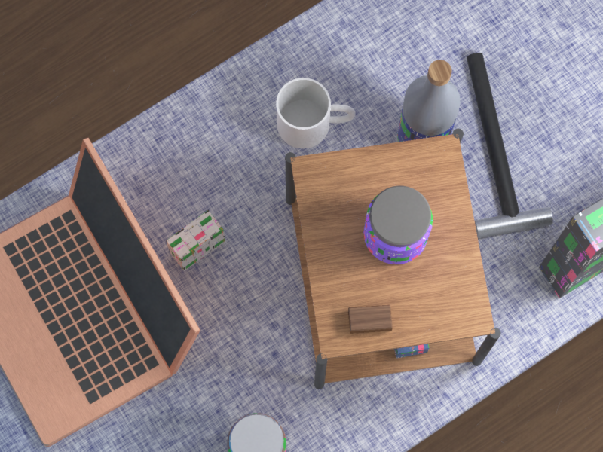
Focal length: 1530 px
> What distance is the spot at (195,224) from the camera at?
Approx. 2.16 m
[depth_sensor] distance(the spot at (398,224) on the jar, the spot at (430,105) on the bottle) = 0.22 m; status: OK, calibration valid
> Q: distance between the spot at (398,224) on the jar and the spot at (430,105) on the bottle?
0.22 m
